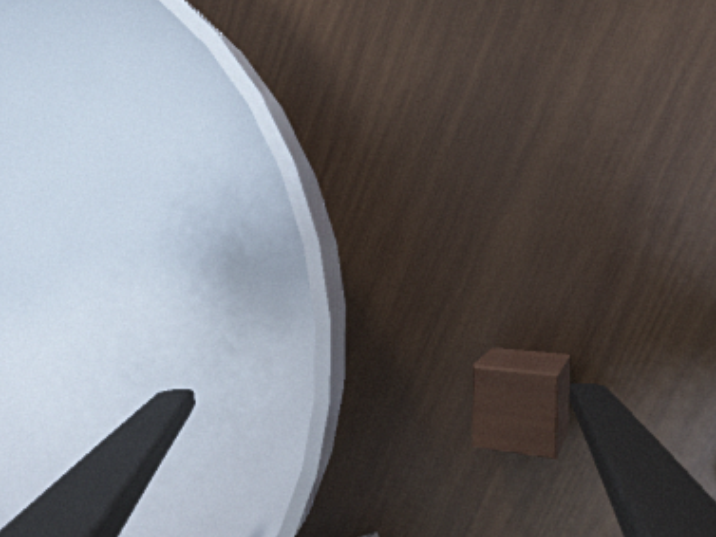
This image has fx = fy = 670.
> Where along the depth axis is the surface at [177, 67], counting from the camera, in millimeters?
Roughly 157 millimeters
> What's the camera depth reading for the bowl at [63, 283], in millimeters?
Roughly 198 millimeters
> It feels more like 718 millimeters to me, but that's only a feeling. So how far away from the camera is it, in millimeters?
Roughly 198 millimeters
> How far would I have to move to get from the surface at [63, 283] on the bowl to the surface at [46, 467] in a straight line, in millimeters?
Roughly 51 millimeters
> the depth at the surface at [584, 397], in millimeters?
Roughly 120 millimeters
